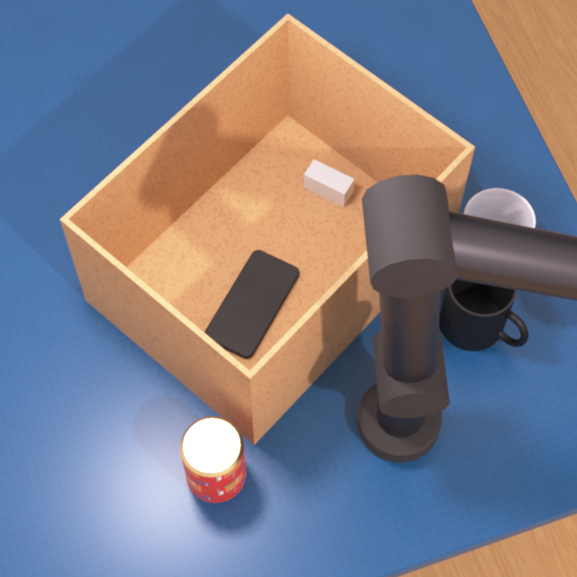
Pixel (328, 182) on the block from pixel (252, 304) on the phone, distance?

0.2 m

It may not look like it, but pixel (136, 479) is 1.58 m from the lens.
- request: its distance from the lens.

1.58 m

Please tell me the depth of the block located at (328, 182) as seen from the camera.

1.72 m

